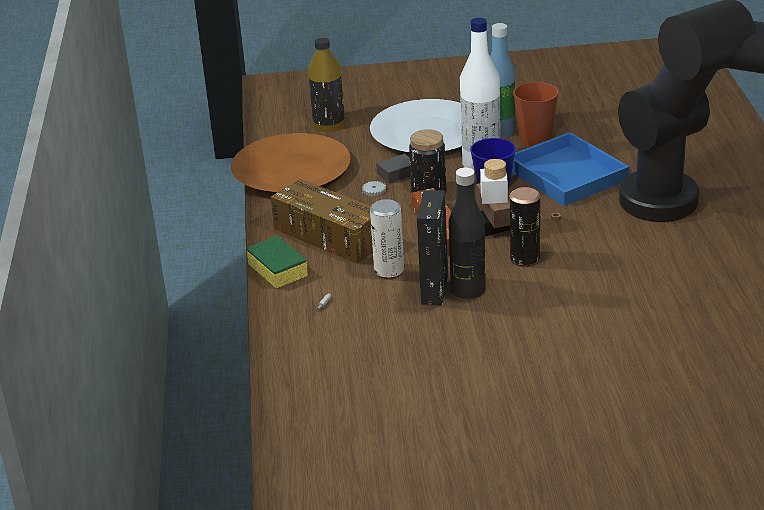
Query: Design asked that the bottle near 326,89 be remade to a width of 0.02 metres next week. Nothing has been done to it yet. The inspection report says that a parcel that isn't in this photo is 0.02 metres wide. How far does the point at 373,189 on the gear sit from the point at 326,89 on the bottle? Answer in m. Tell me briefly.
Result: ~0.29 metres
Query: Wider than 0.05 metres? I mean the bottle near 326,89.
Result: Yes
